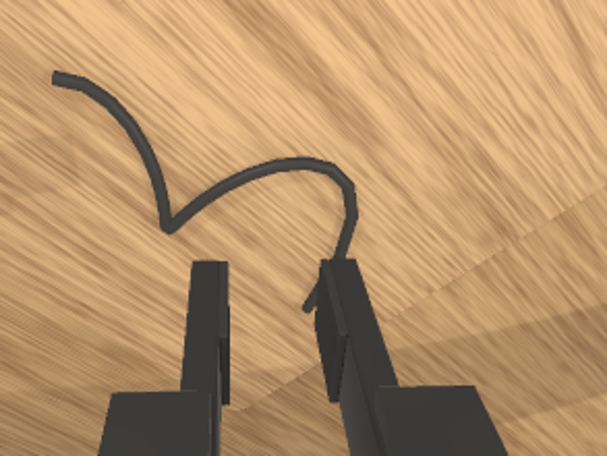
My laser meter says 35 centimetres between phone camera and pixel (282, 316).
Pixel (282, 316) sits 35 centimetres from the camera.
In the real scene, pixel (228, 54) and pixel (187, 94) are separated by 3 centimetres, point to point.
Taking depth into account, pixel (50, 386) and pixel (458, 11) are 36 centimetres apart.
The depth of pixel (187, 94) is 26 centimetres.
